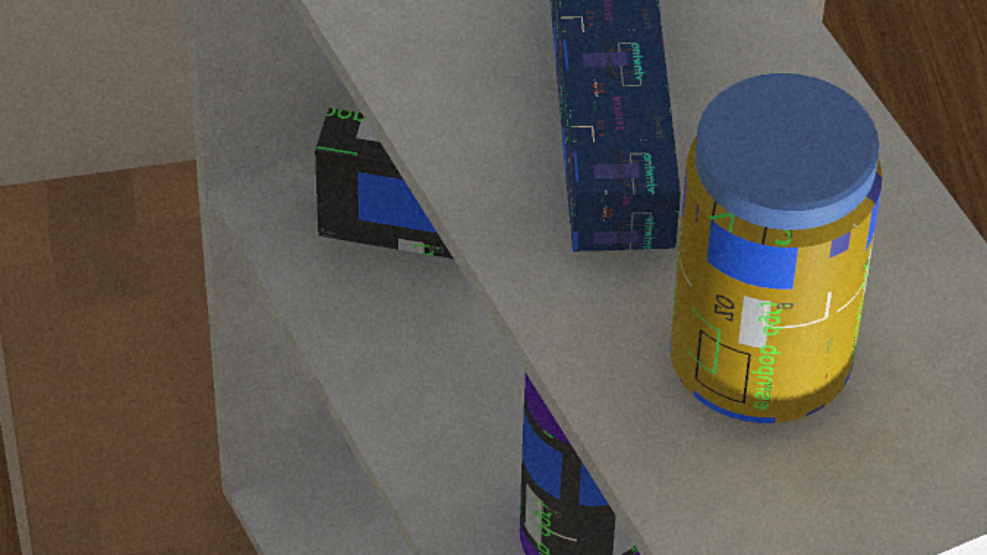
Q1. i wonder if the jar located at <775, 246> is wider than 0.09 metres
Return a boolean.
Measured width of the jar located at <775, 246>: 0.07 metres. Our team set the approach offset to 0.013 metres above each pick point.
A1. False

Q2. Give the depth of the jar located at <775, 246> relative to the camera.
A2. 1.27 metres

